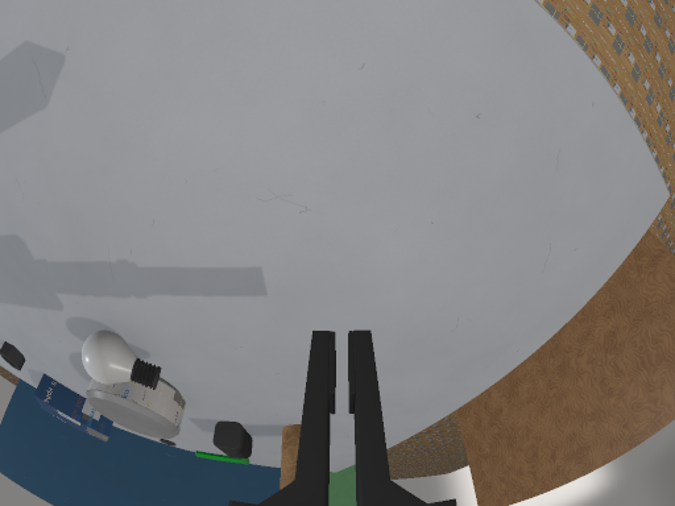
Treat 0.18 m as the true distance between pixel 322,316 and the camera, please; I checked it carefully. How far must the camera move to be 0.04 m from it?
0.14 m
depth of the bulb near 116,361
Approx. 0.168 m
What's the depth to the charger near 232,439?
Approx. 0.278 m
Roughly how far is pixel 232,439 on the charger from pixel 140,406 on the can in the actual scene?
Approx. 0.125 m
